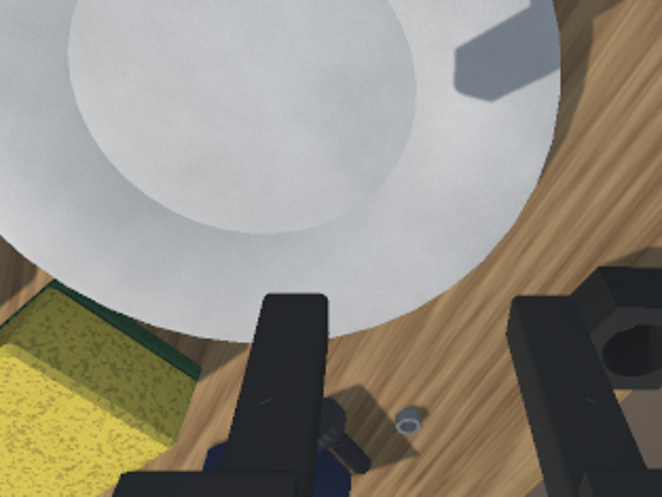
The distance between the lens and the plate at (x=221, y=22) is 0.149 m.
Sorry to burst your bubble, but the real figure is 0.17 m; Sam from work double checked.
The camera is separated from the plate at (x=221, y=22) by 0.17 m.
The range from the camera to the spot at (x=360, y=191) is 0.203 m.
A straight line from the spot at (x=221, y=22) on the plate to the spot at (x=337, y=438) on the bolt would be 0.183 m long.
